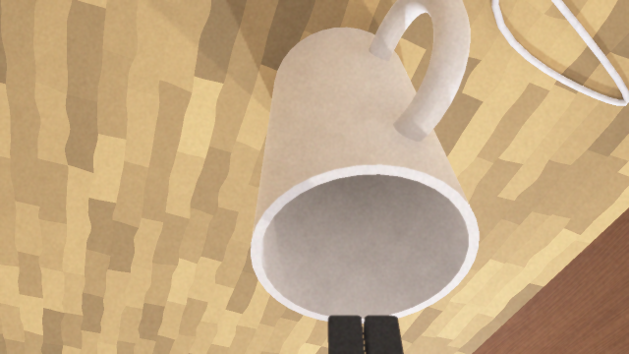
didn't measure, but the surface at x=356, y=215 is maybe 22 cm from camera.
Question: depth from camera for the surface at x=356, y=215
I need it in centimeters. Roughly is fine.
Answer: 19

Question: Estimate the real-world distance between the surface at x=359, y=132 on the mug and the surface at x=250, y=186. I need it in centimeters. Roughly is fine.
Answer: 14

